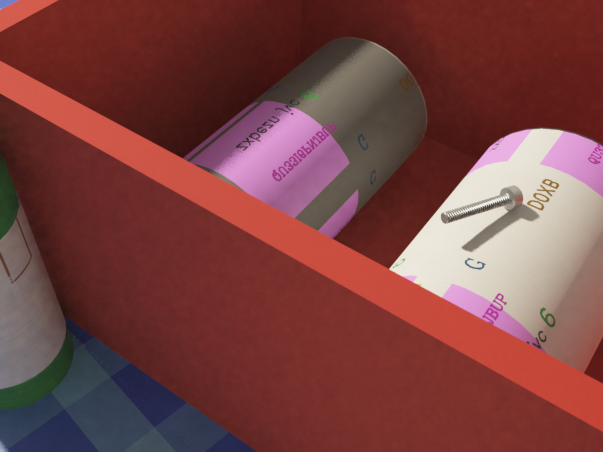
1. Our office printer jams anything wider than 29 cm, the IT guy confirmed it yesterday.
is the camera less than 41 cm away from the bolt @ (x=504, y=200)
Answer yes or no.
Yes.
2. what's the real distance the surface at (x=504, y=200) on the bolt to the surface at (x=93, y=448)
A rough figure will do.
Around 17 cm.
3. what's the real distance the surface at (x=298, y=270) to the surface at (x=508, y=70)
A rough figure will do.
Around 20 cm.
